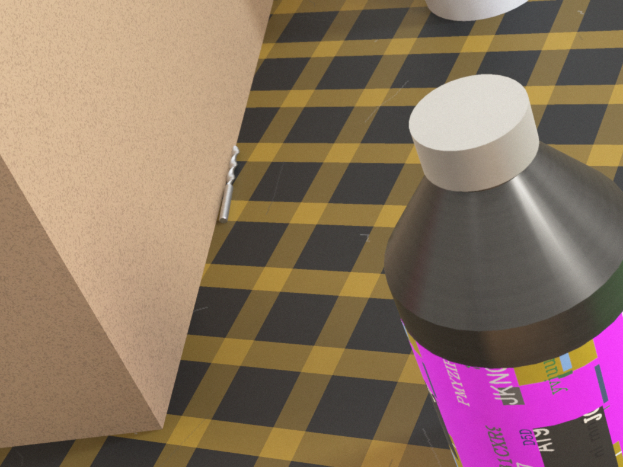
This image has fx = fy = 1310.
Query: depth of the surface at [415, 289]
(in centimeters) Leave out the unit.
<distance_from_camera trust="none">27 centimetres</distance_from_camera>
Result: 34
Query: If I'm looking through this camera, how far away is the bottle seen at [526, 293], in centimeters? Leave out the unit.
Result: 32
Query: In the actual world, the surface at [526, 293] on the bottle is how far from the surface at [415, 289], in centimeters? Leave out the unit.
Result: 3
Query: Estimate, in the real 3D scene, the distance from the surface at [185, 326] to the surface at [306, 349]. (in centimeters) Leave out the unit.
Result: 6
